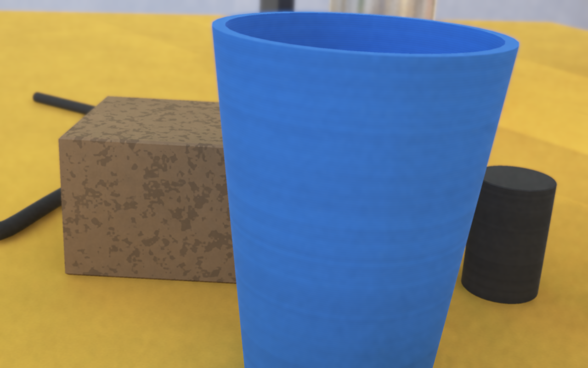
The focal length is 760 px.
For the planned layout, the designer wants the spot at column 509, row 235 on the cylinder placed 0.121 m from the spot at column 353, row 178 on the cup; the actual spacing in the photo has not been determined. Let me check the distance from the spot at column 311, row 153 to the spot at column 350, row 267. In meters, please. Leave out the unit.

0.027

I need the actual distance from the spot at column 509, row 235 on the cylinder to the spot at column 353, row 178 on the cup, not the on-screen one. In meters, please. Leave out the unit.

0.104

